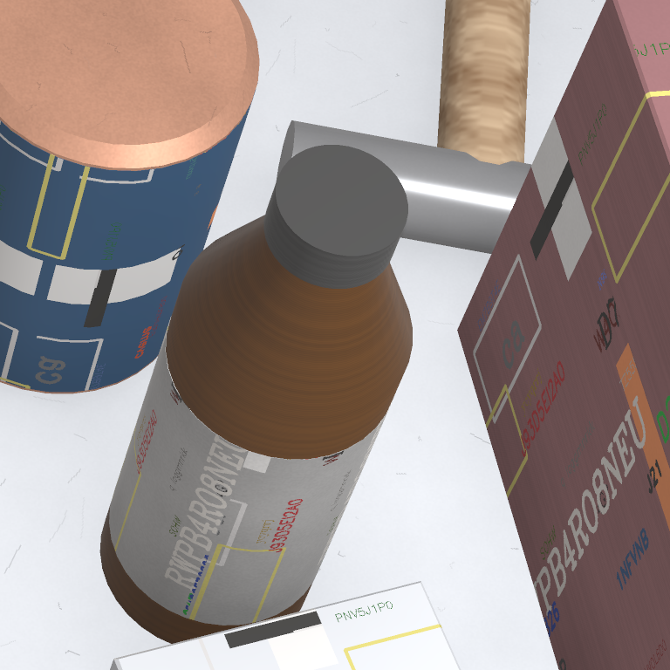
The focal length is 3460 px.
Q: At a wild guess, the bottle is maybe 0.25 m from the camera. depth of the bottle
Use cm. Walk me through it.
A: Real span ~ 5.5 cm
Endpoints: (160, 351), (373, 442)
Span in pixels = sqrt((373 - 160)**2 + (442 - 351)**2) = 232 px
Depth = focal length * real span / span in pixels = 3460 * 5.5 / 232 = 82.0 cm
